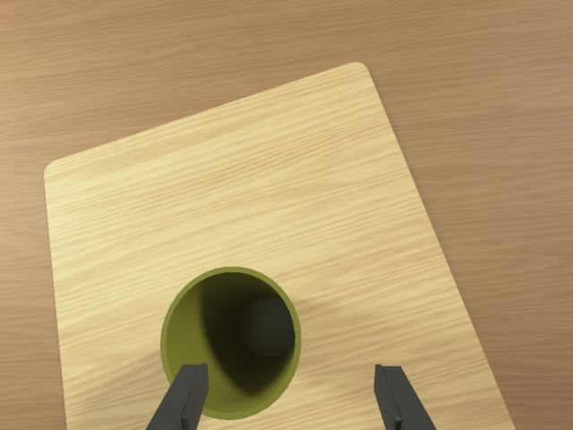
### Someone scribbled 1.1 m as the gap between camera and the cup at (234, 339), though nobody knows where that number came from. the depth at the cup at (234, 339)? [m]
0.263

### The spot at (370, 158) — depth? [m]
0.306

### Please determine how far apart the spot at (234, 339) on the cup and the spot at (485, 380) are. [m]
0.184

